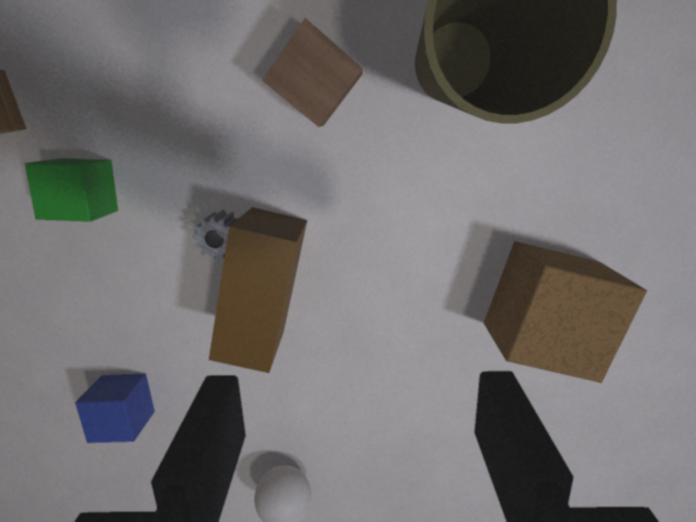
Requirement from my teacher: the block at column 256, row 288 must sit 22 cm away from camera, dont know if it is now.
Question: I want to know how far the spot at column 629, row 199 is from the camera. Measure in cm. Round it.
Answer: 28 cm

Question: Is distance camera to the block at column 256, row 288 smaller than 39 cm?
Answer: Yes

